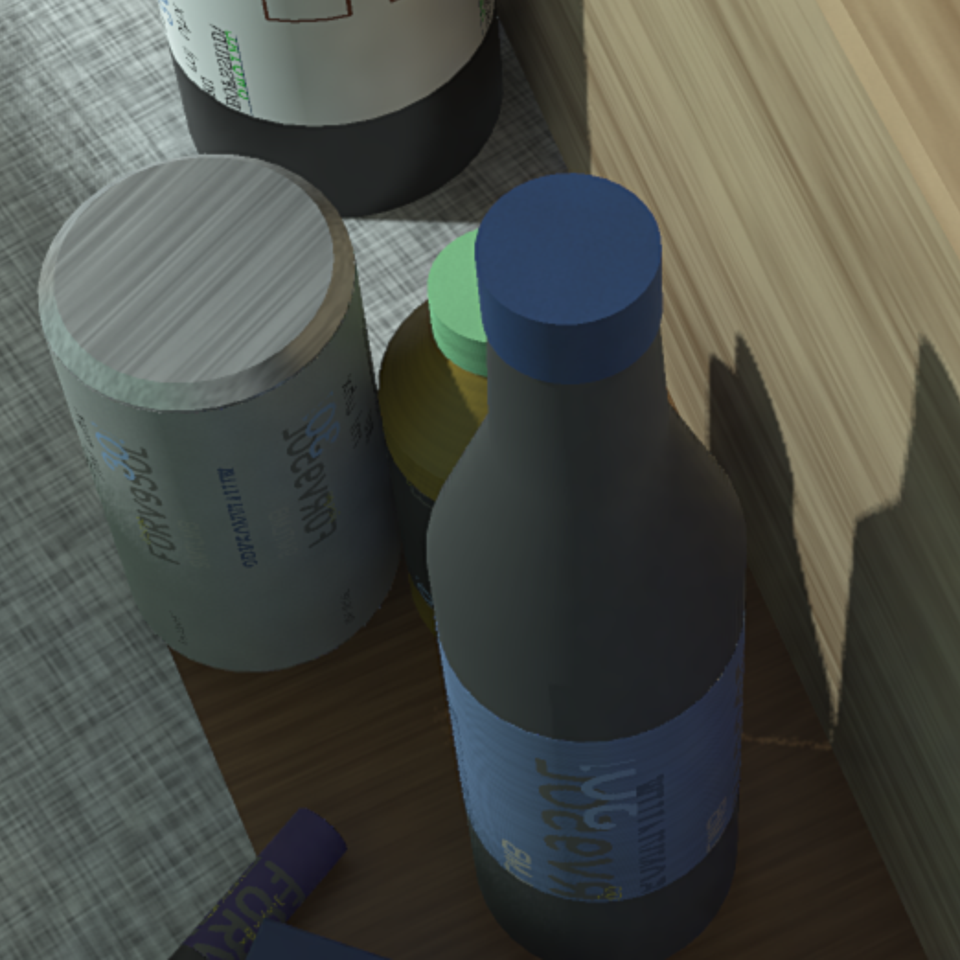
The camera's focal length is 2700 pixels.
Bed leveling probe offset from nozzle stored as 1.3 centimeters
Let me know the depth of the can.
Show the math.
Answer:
Actual size ≈ 6.4 cm
Opposite edges: (86, 460), (372, 365)
Size in pixels = √((372 − 86)² + (460 − 365)²) = 301 px
Depth = focal length × actual size / size in pixels = 2700 × 6.4 / 301 = 57.4 cm
